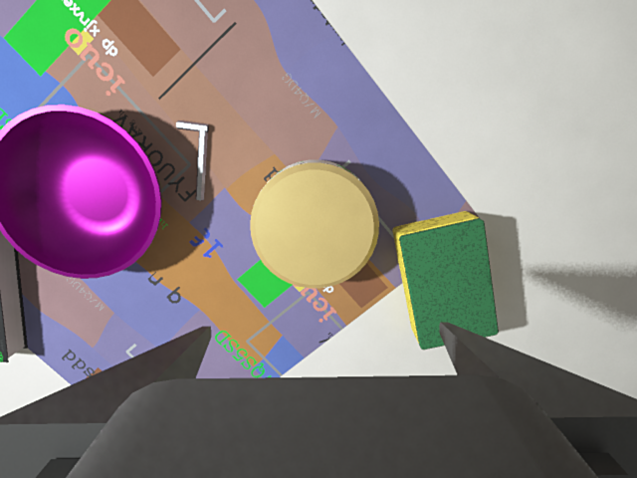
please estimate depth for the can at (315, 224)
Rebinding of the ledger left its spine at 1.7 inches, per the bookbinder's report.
approx. 10.3 inches
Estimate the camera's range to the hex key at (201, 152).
approx. 11 inches
